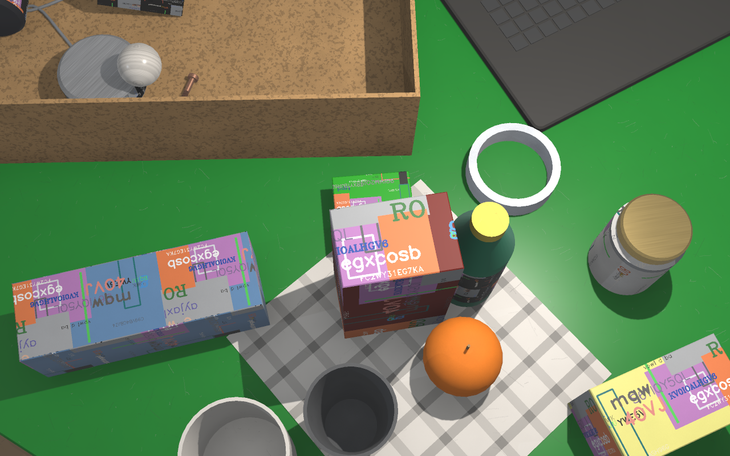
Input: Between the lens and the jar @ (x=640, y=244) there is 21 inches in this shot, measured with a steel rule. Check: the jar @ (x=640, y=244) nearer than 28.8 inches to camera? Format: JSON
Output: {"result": true}
